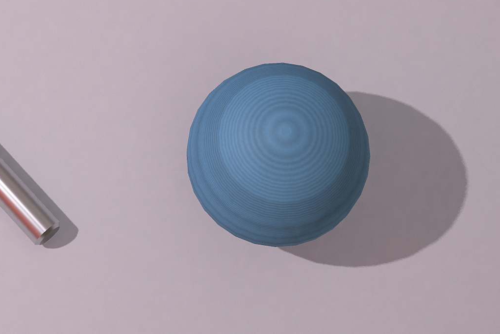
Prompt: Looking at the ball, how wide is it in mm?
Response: 55 millimeters.

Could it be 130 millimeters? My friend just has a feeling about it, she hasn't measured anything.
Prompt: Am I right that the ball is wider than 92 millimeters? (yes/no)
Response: No.

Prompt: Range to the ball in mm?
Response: 435 millimeters.

